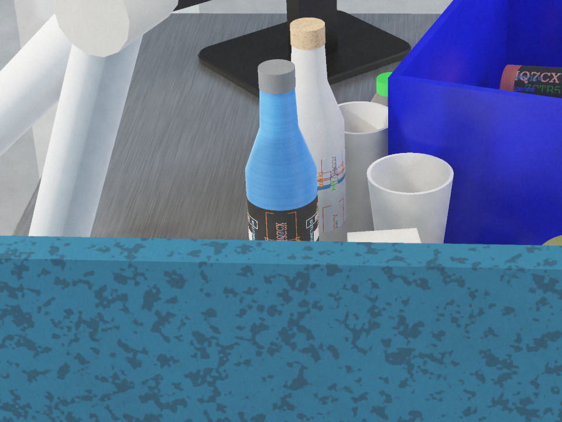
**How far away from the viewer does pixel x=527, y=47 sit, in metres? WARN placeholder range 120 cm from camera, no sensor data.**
1.6m

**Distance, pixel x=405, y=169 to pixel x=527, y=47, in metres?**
0.392m

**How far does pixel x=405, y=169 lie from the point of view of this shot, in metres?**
1.276m

